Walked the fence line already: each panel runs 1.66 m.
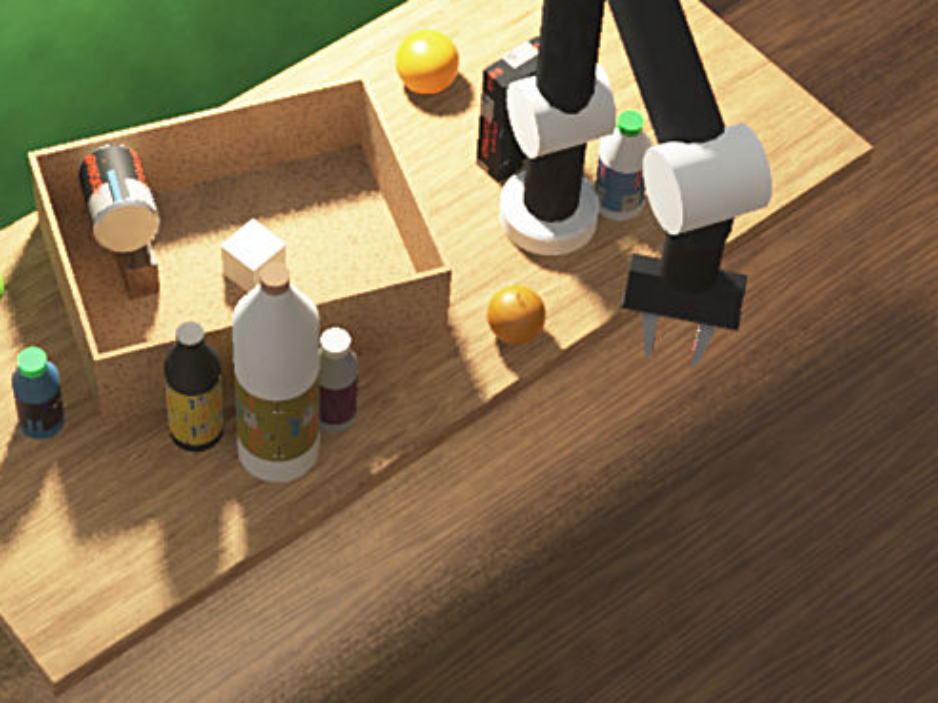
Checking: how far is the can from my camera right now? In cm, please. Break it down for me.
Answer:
True span ≈ 7.2 cm
Edge pixels: (88, 207), (150, 189)
Span in pixels = √((150 − 88)² + (207 − 189)²) = 65 px
Focal length ≈ 2380 px
Depth = focal length × true span ÷ span in pixels = 2380 × 7.2 ÷ 65 = 263.6 cm
